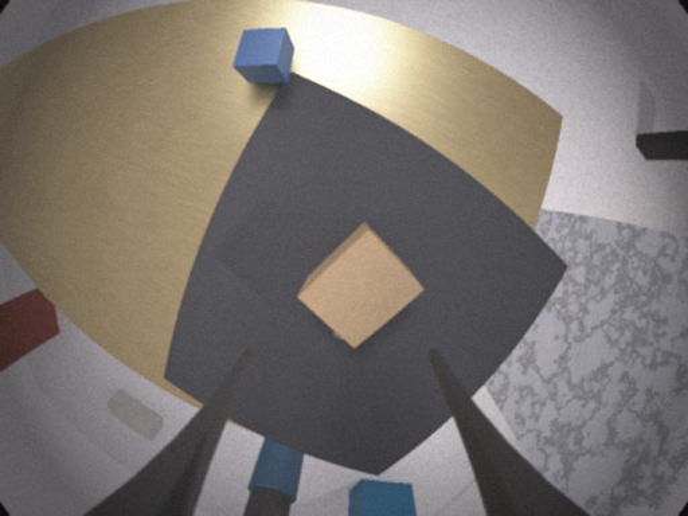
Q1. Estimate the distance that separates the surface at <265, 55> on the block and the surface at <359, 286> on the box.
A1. 19.2 centimetres.

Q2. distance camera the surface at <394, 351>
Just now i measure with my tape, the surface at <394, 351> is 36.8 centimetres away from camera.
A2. 36.8 centimetres.

